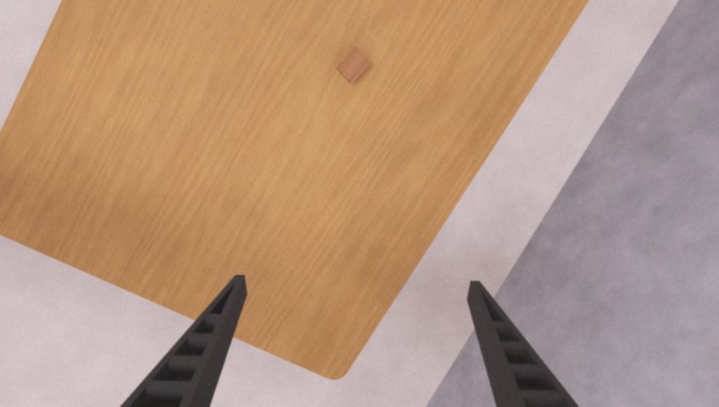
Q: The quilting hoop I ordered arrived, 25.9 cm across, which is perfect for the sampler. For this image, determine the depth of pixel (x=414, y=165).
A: 41.6 cm
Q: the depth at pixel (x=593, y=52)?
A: 41.5 cm
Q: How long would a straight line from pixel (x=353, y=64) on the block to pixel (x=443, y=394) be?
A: 76 cm
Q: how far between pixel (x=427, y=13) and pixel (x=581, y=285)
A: 53.4 cm
